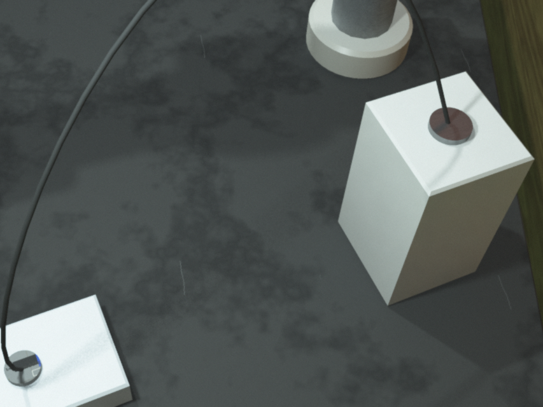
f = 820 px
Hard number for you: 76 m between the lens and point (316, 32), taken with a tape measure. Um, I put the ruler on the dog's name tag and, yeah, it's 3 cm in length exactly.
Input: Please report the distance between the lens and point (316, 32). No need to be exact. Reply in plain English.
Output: It looks closer to 76 cm, so I'd double-check that 76 m.
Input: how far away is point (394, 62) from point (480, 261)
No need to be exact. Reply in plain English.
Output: Roughly 22 cm.
